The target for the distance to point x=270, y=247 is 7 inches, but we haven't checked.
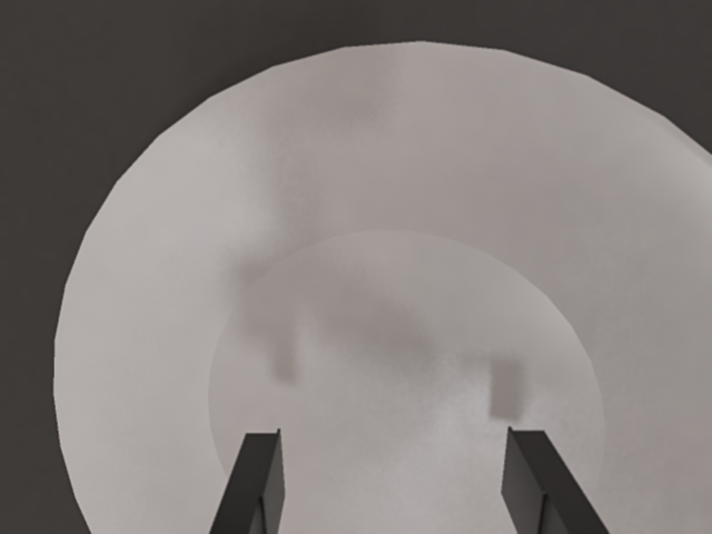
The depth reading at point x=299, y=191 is 6 inches.
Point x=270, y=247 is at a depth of 6 inches.
